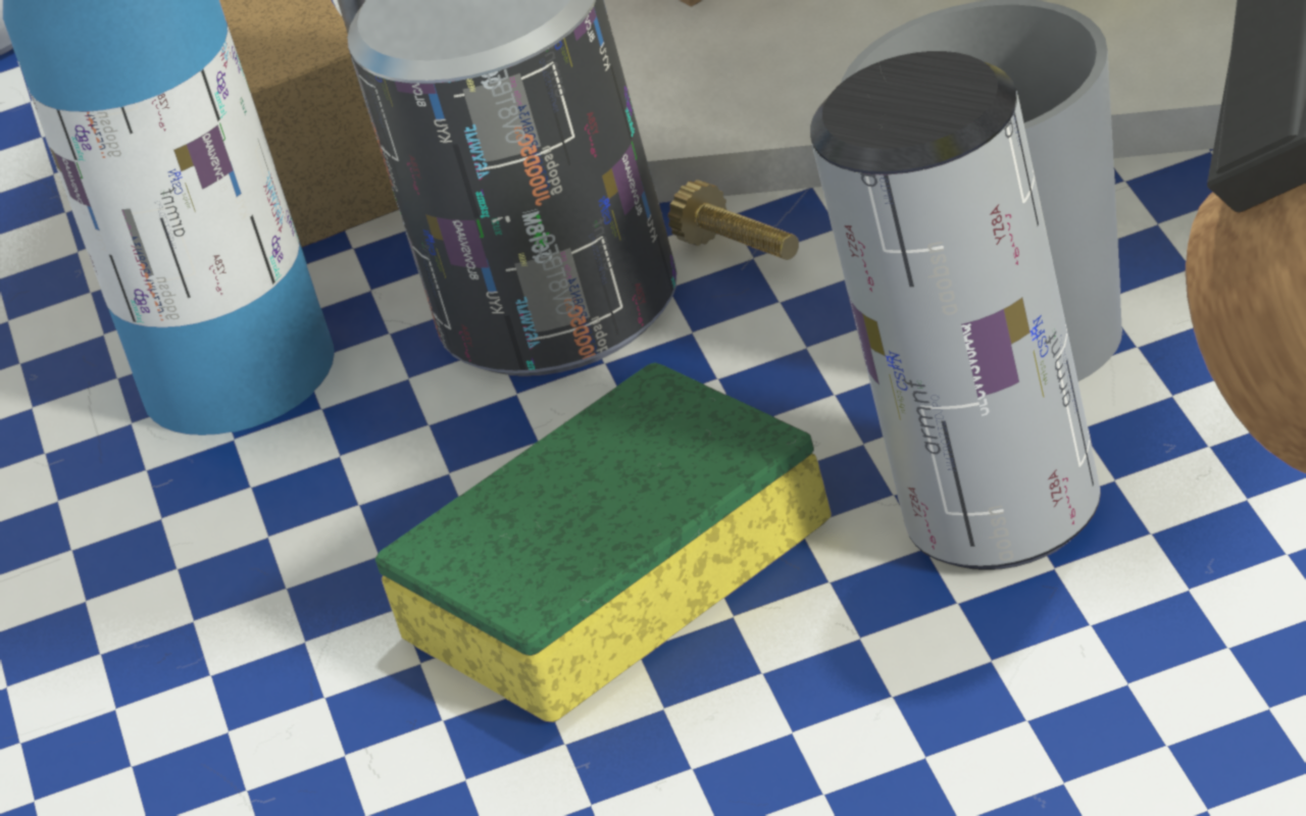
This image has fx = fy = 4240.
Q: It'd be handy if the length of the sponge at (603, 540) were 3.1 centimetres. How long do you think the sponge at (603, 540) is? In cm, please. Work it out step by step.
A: Distance from the camera ≈ 114.2 cm
Edge pixels: (437, 658), (778, 419)
Size in pixels = √((778 − 437)² + (658 − 419)²) = 416 px
Actual size = distance from the camera × size in pixels / focal length = 114.2 × 416 / 4240 = 11.2 cm
